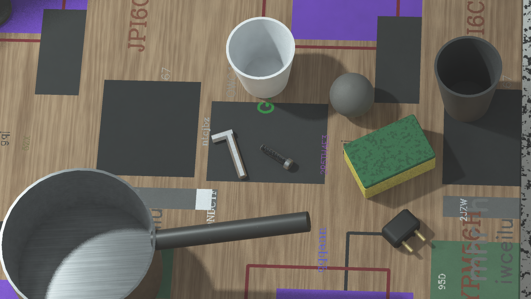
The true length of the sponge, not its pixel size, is 0.3 ft.
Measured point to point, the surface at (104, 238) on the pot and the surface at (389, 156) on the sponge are 1.1 ft apart.
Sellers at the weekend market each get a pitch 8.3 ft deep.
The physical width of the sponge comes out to 0.2 ft.
